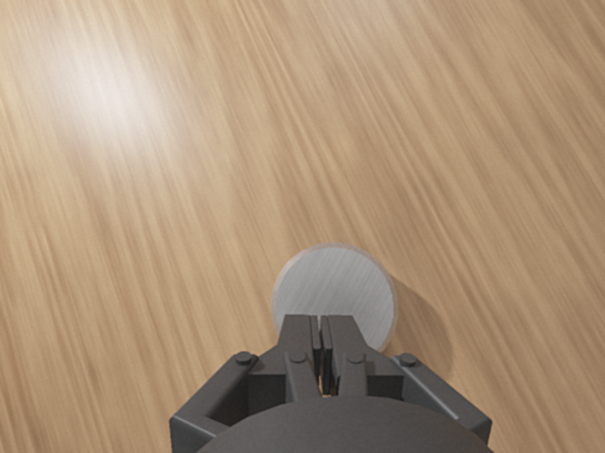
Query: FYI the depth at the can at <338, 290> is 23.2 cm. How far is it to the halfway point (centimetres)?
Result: 11.6 cm
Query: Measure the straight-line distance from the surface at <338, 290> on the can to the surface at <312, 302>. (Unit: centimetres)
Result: 1.9 cm
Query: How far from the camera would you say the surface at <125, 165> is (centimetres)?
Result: 29.5 cm
